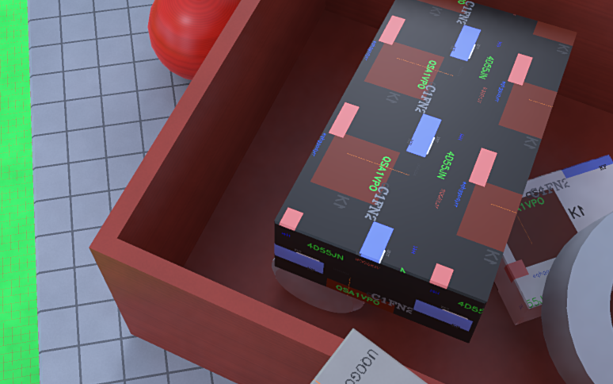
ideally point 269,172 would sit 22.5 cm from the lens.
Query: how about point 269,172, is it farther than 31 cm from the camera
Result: yes
